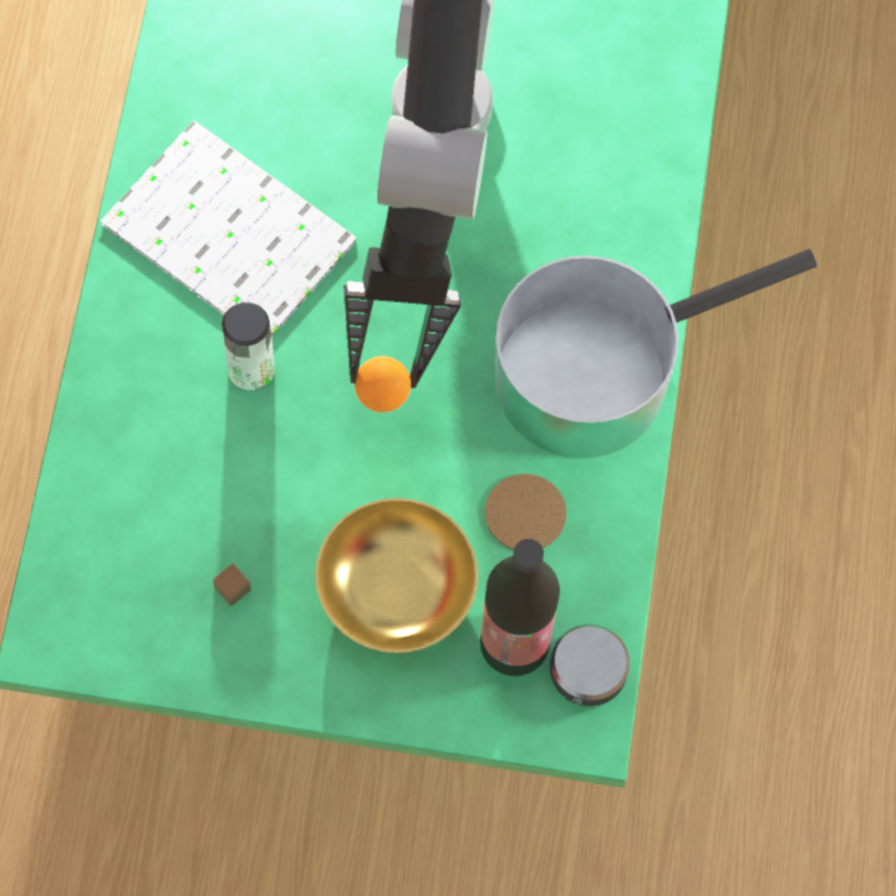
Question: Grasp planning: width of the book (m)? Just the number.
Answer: 0.17

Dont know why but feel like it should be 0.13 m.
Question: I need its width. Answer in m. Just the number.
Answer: 0.17

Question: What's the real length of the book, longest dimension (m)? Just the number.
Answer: 0.25

